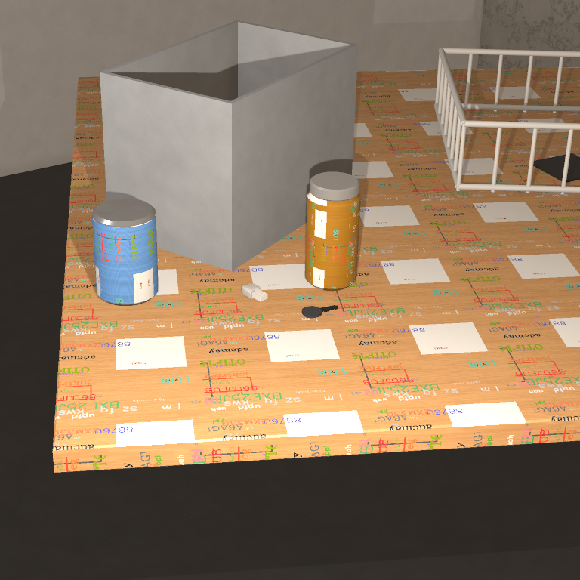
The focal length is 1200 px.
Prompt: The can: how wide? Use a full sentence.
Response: The span of the can from edge to edge is 0.07 m.

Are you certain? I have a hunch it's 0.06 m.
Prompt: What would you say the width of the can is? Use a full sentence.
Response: The span of the can from edge to edge is 0.07 m.

